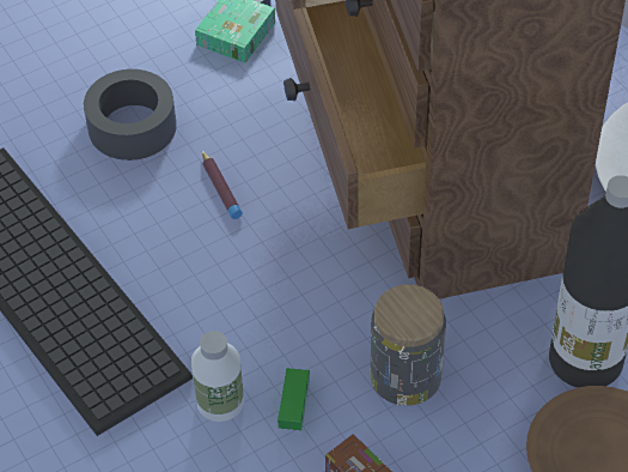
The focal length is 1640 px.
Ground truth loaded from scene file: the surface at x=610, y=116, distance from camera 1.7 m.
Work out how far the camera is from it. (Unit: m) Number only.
1.7

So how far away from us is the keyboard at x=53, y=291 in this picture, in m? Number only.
1.6

